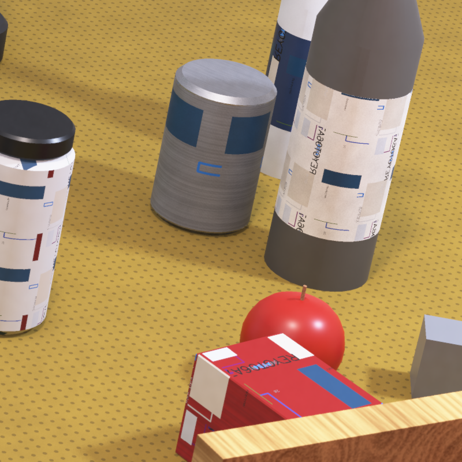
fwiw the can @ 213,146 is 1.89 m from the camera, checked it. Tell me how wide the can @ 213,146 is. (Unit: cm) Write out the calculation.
Depth = 189.0 cm, as given
Edge pixels: (163, 137), (262, 157)
Size in pixels = √((262 − 163)² + (157 − 137)²) = 101 px
Focal length ≈ 2920 px
Actual size = depth × size in pixels ÷ focal length = 189.0 × 101 ÷ 2920 = 6.5 cm
